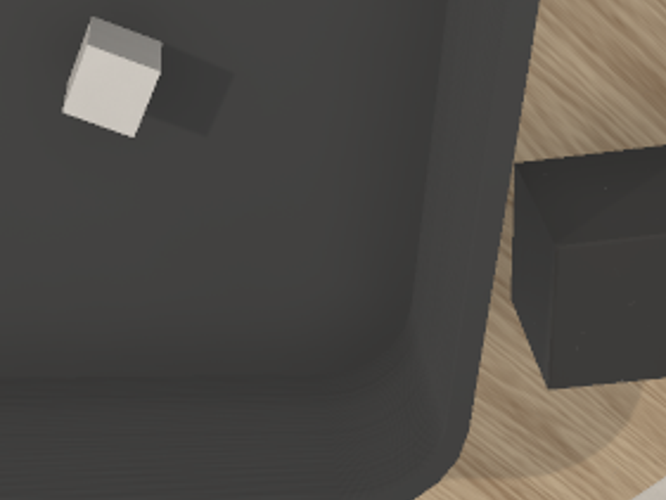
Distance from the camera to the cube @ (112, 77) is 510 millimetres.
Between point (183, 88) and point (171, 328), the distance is 135 millimetres.
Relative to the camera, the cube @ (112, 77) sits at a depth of 510 millimetres.
